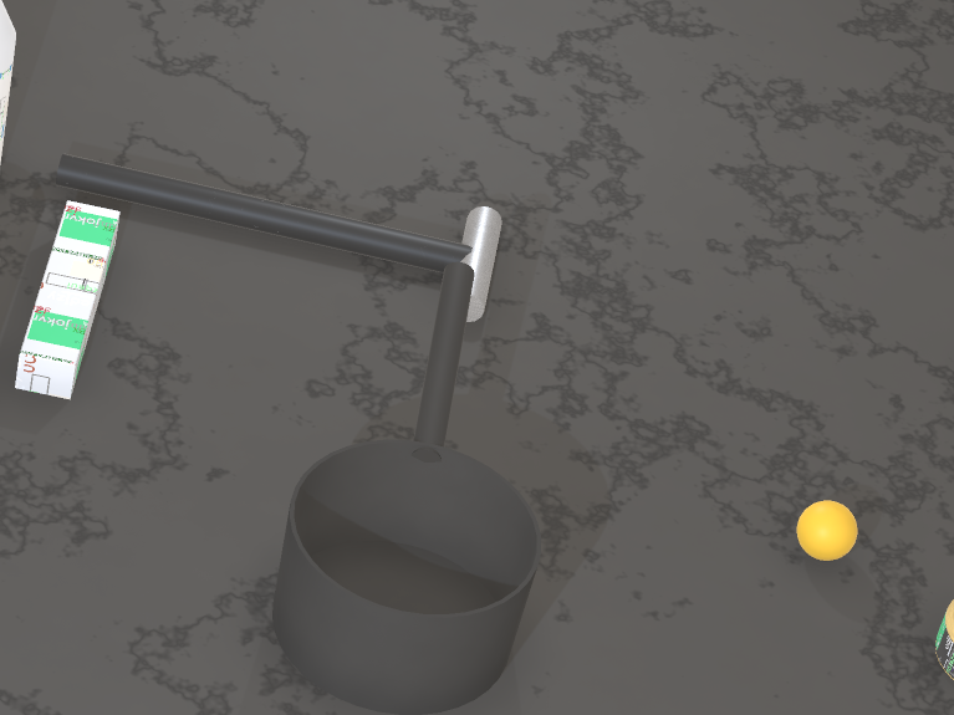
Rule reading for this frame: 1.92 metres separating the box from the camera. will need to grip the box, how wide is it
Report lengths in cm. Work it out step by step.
Distance ≈ 192.0 cm, as given
Endpoints: (39, 291), (96, 308)
Size in pixels = √((96 − 39)² + (308 − 291)²) = 59 px
Focal length ≈ 3630 px
True size = distance × size in pixels / focal length = 192.0 × 59 / 3630 = 3.1 cm
